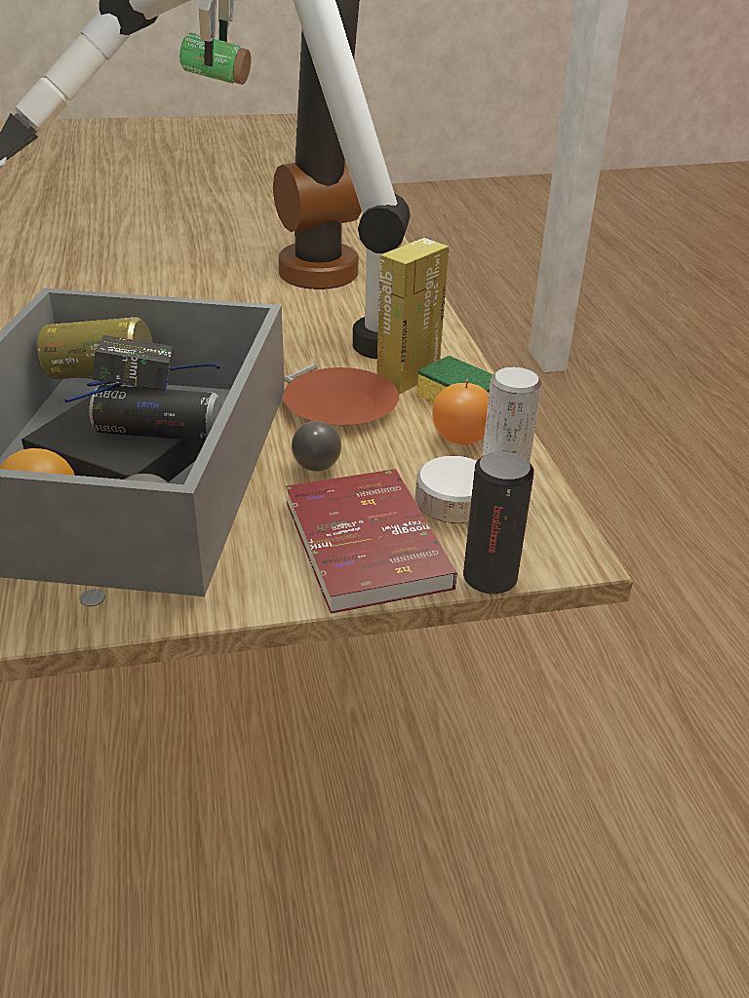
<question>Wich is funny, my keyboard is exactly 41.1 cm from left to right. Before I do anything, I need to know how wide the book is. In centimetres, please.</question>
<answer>12.7 cm</answer>
